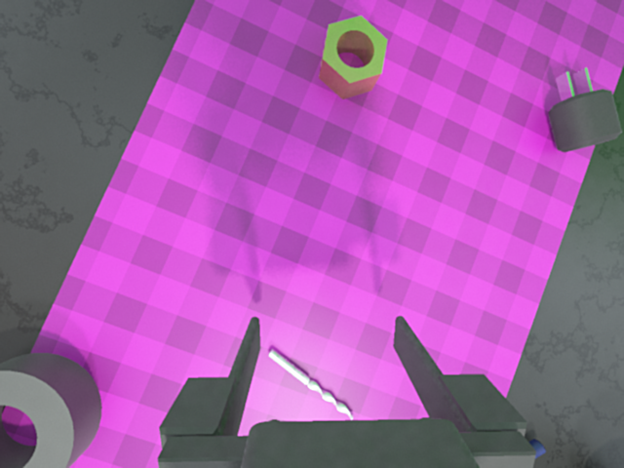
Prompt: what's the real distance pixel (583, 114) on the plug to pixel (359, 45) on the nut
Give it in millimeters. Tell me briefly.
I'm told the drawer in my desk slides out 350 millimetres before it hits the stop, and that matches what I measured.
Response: The distance is about 133 millimetres.

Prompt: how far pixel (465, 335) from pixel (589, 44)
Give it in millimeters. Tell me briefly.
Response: About 206 millimetres, straight-line.

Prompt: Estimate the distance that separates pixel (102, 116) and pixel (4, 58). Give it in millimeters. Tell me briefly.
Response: About 55 millimetres.

